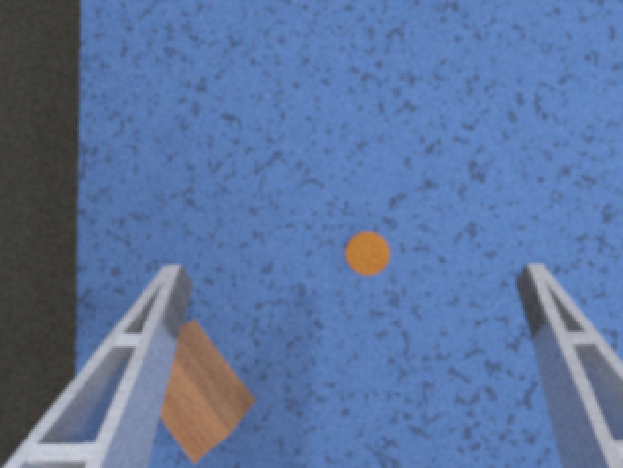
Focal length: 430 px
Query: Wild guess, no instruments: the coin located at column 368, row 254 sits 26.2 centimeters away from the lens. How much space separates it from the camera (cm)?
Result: The depth is 22.7 cm.
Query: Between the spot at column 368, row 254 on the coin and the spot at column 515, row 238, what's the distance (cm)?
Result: 7.6 cm or so.
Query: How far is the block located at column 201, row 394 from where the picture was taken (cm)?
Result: 21.9 cm.
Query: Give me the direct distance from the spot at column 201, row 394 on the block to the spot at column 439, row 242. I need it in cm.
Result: ~13.6 cm
